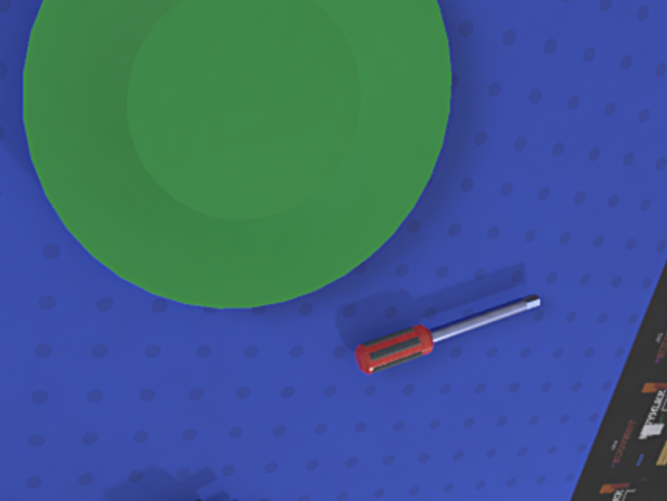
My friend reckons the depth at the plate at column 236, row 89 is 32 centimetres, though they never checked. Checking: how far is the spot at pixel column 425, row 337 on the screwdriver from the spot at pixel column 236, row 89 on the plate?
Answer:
Approximately 19 centimetres.
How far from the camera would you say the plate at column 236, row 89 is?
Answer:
Approximately 33 centimetres.
